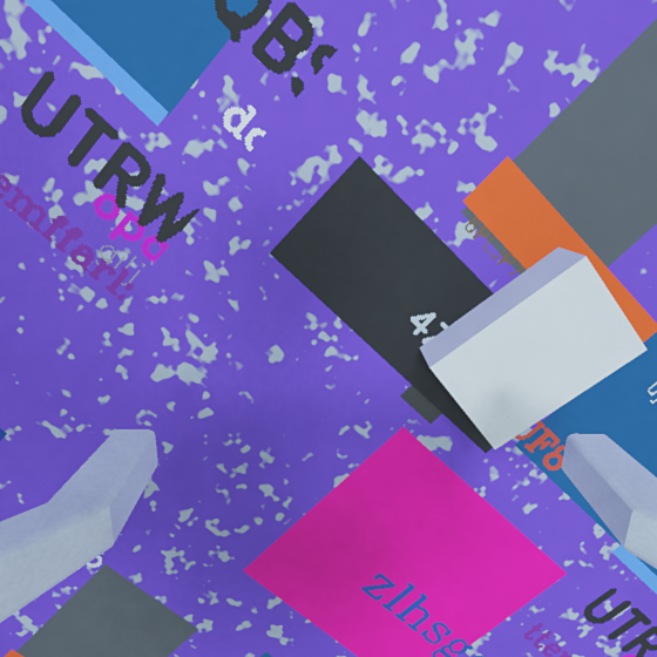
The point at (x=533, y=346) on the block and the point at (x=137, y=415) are 15 cm apart.
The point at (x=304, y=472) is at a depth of 21 cm.
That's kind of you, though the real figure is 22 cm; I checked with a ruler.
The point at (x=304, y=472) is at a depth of 22 cm.
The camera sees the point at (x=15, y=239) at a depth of 19 cm.
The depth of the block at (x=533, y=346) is 18 cm.
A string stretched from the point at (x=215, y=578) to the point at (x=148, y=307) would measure 13 cm.
